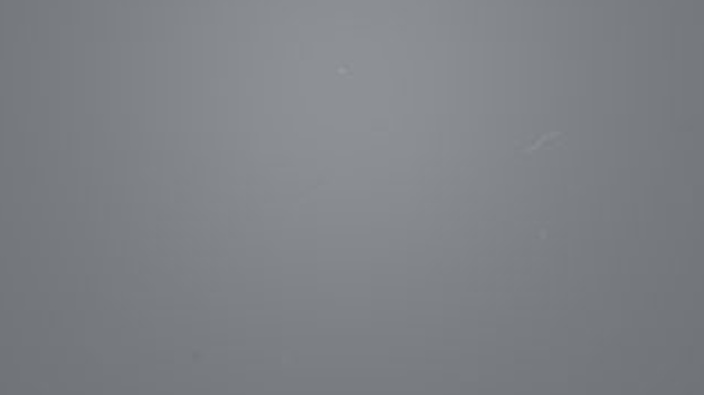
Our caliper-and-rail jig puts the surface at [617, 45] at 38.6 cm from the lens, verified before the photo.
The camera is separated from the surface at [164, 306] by 42.9 cm.
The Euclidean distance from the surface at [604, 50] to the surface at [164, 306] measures 19.7 cm.
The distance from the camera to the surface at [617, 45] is 38.6 cm.
